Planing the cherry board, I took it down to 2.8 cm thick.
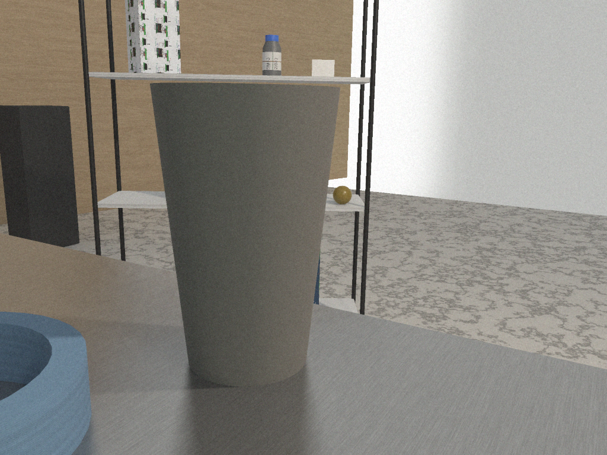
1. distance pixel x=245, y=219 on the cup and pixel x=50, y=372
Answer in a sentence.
Between pixel x=245, y=219 on the cup and pixel x=50, y=372, the distance is 7.8 cm.
